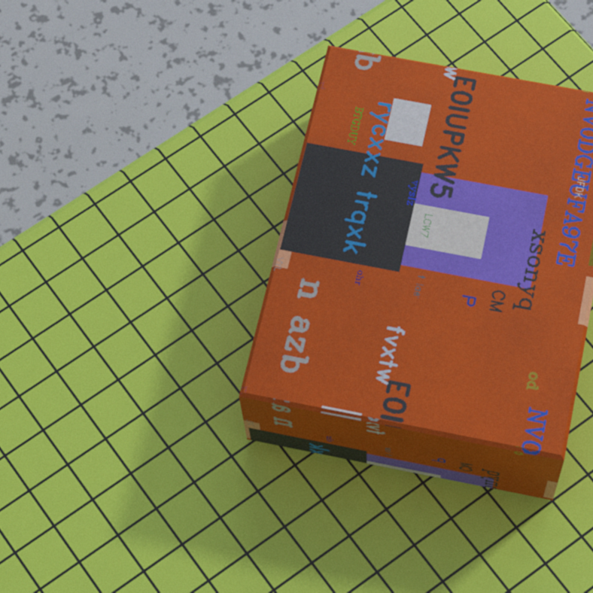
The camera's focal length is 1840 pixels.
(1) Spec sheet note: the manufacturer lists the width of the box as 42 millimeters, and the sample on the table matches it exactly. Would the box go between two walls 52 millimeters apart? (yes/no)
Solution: Yes.
